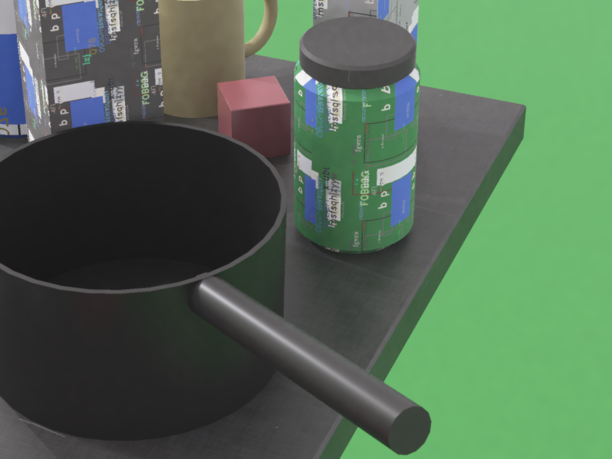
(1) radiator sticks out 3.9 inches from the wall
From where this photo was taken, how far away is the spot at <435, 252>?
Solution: 38 inches
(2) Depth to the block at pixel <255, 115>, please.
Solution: 40.9 inches
